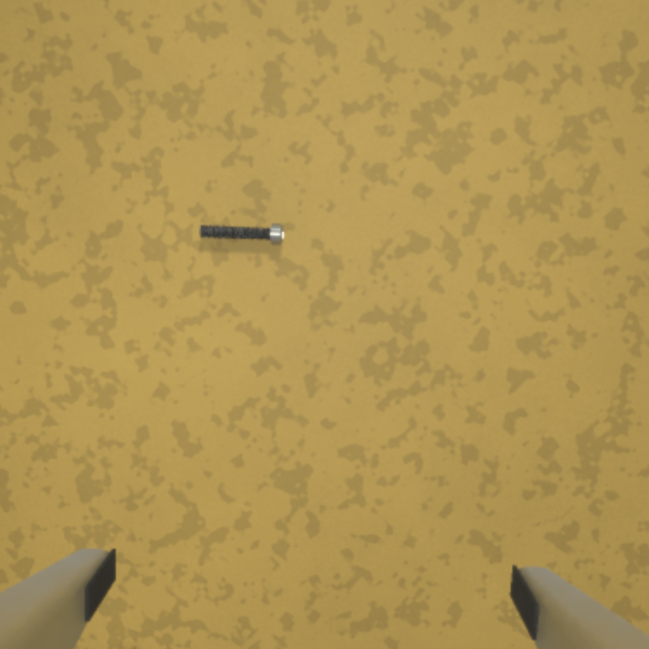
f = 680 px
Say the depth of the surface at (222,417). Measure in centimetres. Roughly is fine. 16cm from the camera.
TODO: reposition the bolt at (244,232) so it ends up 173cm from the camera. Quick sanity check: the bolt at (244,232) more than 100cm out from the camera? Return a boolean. false
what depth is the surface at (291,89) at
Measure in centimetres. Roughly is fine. Looks like 15cm.
